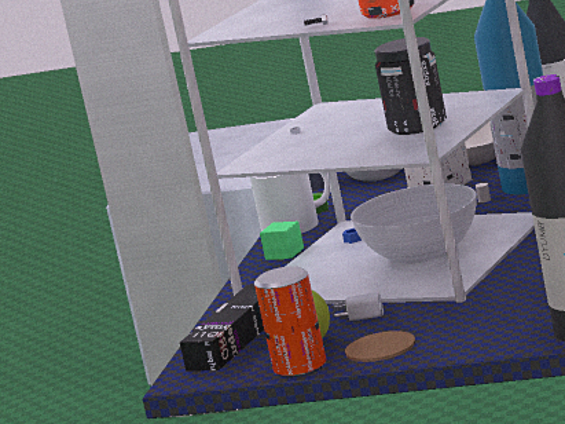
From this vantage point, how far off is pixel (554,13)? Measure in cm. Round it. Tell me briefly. Pixel (554,13) sits about 333 cm away.
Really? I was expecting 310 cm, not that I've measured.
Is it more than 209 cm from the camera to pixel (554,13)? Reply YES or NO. YES
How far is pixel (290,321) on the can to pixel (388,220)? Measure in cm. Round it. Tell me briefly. They're about 45 cm apart.
